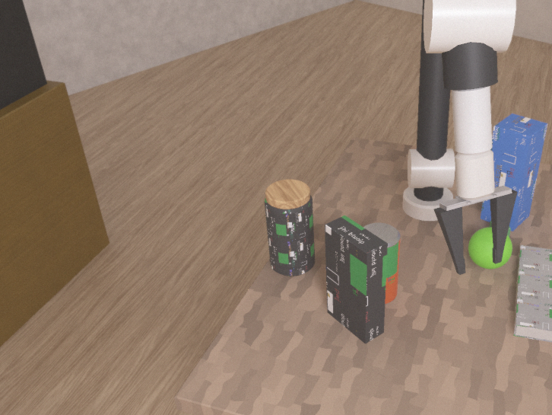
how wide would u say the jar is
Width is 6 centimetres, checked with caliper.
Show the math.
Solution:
Actual size ≈ 6.0 cm (as stated)
There's nothing to calculate: the width is 6.0 cm.
